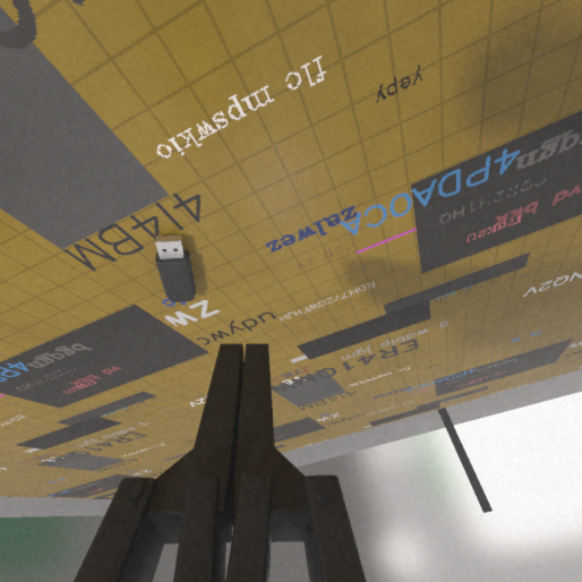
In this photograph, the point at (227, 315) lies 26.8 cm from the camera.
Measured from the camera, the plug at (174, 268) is 20 cm away.
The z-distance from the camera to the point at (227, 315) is 26.8 cm.
